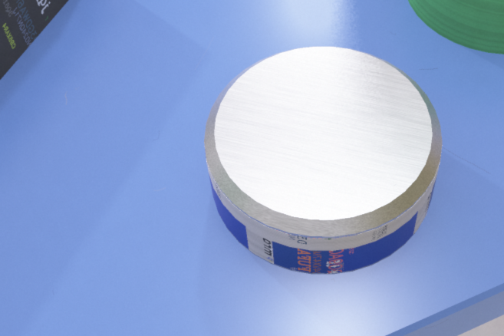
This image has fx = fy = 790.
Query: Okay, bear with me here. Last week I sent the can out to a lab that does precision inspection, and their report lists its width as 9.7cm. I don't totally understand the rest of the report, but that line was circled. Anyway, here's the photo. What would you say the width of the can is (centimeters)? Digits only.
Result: 9.7
